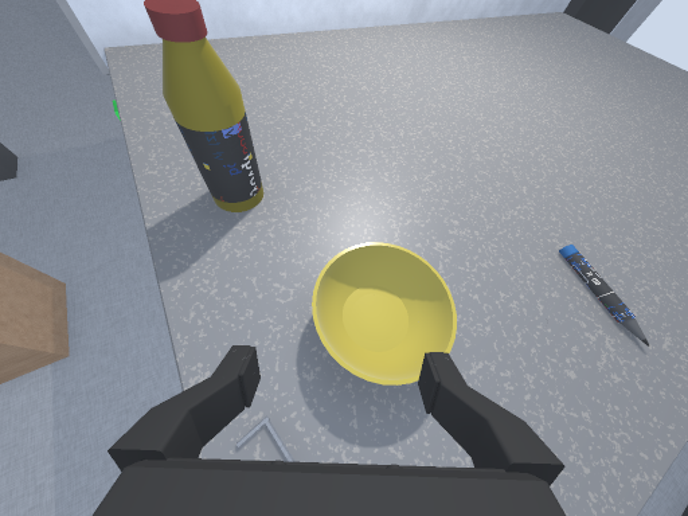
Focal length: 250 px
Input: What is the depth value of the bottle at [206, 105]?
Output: approx. 17.4 centimetres
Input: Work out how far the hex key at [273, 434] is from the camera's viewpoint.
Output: approx. 17.2 centimetres
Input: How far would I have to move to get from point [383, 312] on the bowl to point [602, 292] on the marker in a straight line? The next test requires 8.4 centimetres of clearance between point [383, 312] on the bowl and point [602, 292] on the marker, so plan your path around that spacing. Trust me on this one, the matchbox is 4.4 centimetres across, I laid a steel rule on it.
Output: approx. 23.3 centimetres
